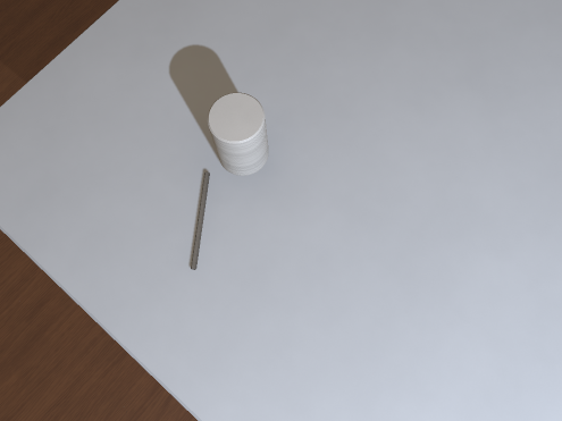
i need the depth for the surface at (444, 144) About 42 cm from the camera.
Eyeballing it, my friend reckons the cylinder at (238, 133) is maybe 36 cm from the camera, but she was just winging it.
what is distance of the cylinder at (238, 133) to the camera Its depth is about 36.2 cm.
